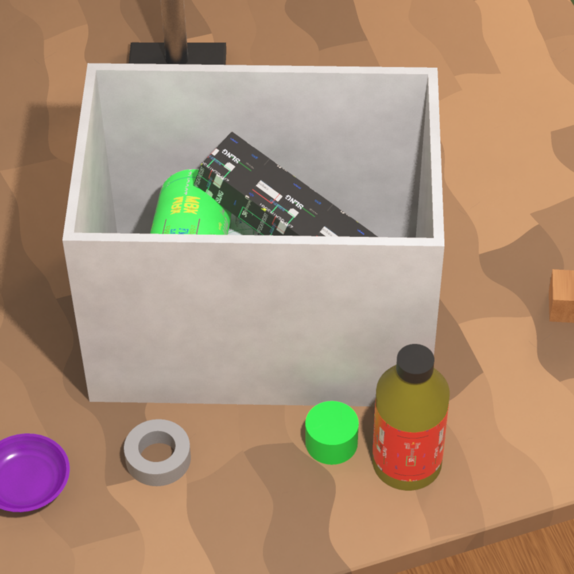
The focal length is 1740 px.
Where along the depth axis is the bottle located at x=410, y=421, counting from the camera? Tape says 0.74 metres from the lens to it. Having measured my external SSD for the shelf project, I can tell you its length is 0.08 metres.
0.74 metres
